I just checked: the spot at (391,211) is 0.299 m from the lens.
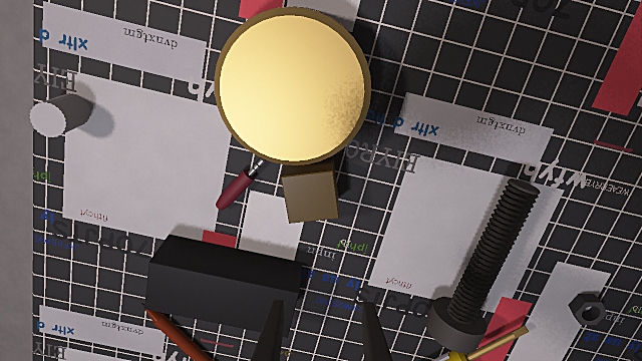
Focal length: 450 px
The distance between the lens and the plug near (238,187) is 0.285 m.
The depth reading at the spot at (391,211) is 0.299 m.
